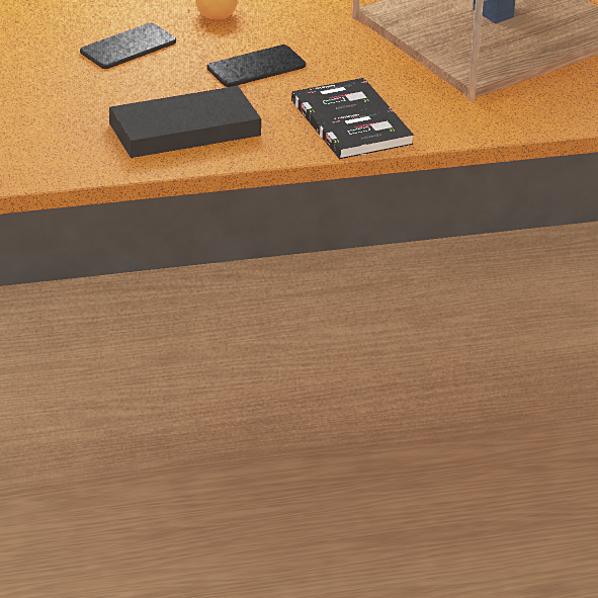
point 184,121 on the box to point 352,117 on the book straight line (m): 0.26
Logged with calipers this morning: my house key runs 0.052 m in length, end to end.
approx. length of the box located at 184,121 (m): 0.21
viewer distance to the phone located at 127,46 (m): 4.3
